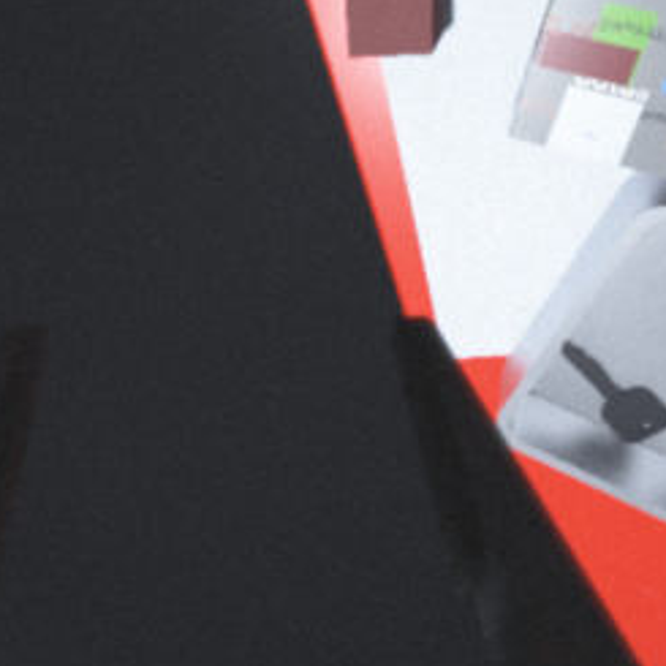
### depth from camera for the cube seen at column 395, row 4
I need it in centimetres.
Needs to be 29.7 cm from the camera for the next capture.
Approx. 25 cm

